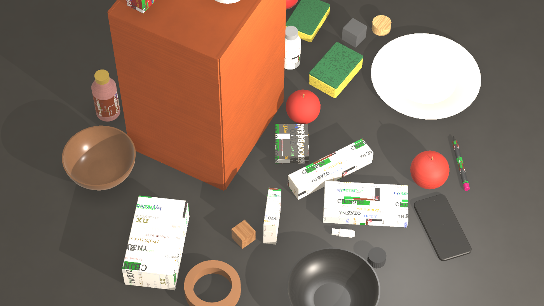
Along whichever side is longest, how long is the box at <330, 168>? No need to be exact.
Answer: 0.2m.
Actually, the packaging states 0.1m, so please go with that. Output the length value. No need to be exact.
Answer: 0.1m.
